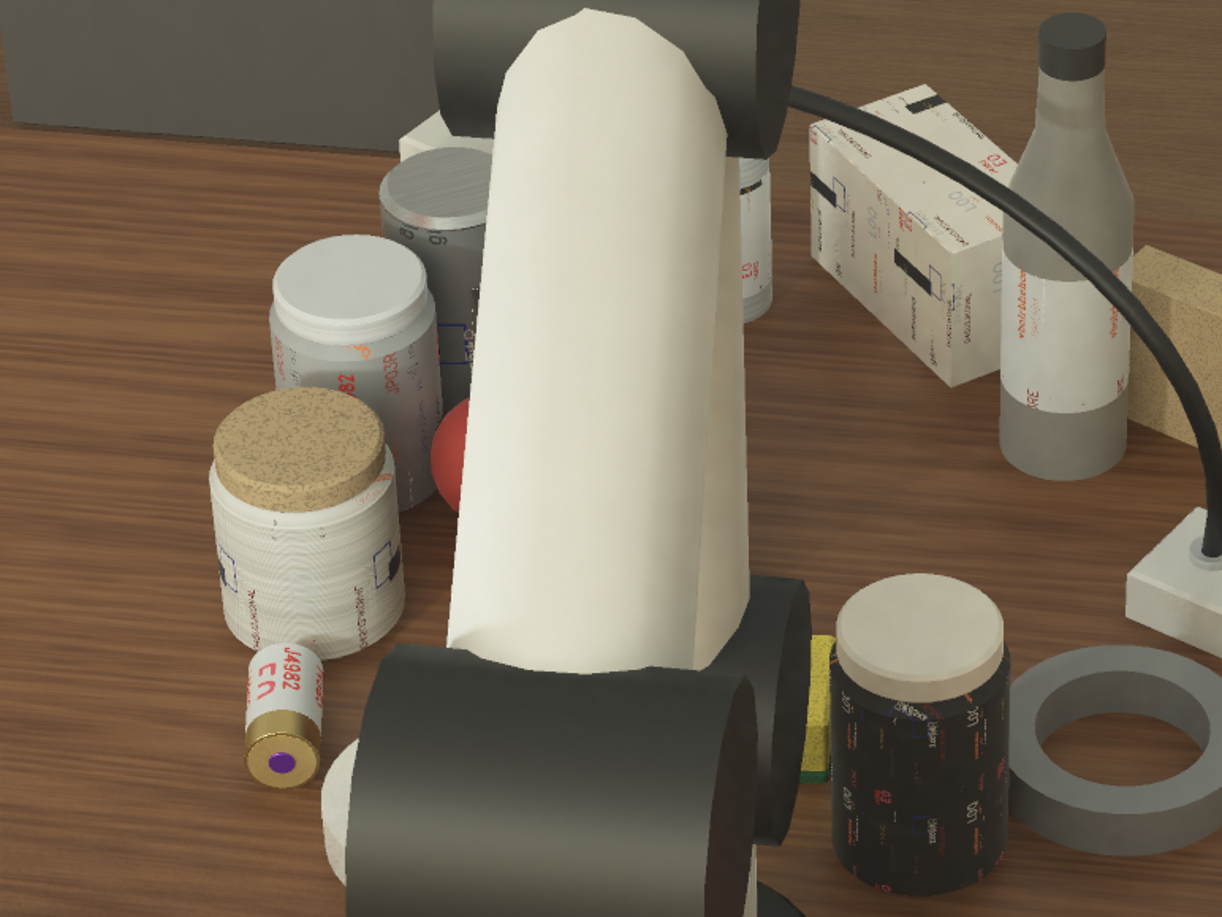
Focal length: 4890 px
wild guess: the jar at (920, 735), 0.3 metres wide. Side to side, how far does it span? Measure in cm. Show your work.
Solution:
Distance ≈ 203.2 cm
Edge pixels: (831, 734), (1009, 734)
Span in pixels = 1009 - 831 = 178 px
Real span = distance * span in pixels / focal length = 203.2 * 178 / 4890 = 7.4 cm
